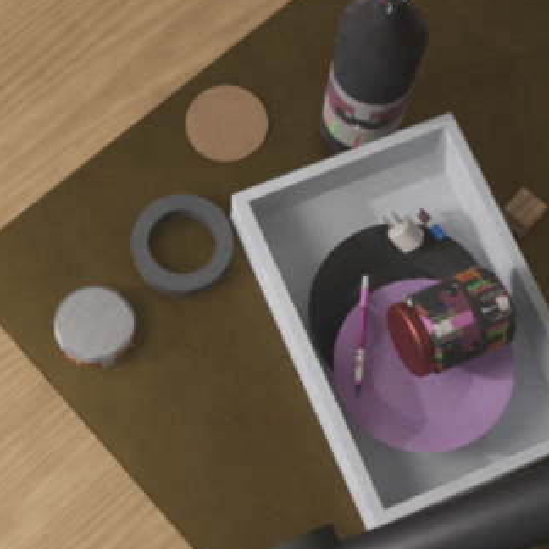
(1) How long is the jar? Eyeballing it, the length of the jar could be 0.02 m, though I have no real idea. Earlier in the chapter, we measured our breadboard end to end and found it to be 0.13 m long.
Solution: 0.13 m
